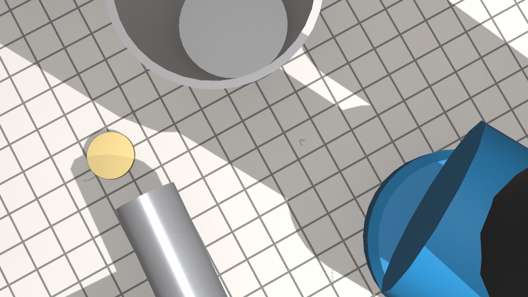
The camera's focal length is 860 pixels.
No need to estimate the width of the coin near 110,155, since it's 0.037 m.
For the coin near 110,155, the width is 0.037 m.
